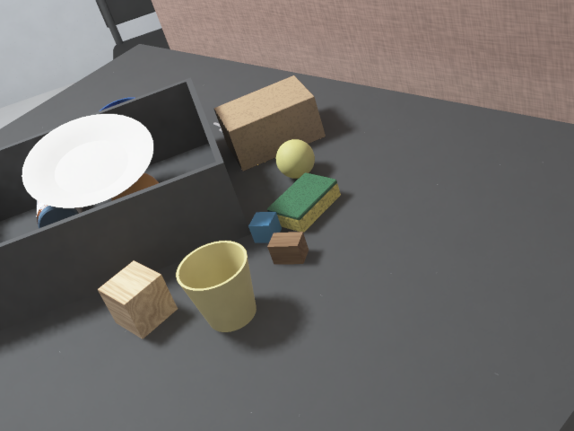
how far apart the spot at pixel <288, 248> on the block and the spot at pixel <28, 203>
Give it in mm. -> around 530mm
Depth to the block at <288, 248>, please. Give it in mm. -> around 978mm
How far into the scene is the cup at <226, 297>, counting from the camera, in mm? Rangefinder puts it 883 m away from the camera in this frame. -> I think there's been a mix-up: it looks like 883mm, not 883 m.
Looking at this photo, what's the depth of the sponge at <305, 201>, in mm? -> around 1048mm
